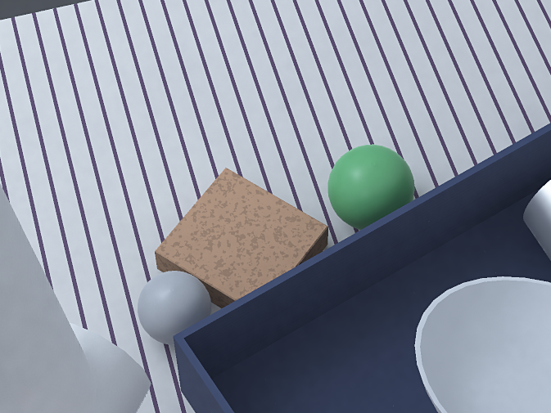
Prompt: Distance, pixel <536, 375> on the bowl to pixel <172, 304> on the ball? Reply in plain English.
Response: Pixel <536, 375> on the bowl and pixel <172, 304> on the ball are 222 millimetres apart.

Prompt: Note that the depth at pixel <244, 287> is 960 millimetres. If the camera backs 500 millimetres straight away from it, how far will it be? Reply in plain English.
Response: That would be 1460 millimetres.

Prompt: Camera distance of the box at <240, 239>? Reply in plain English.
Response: The box at <240, 239> has a depth from the camera of 980 millimetres.

